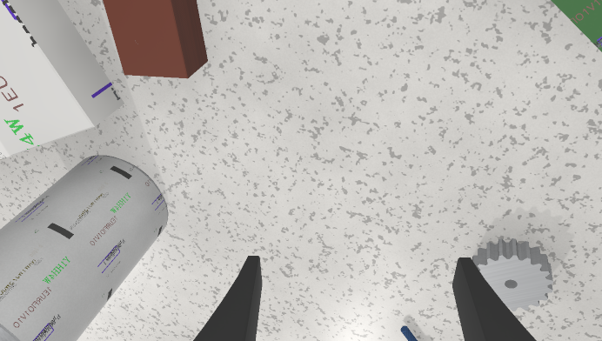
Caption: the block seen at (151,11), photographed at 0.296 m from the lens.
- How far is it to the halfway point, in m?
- 0.148 m
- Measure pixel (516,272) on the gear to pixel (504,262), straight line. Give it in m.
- 0.012 m
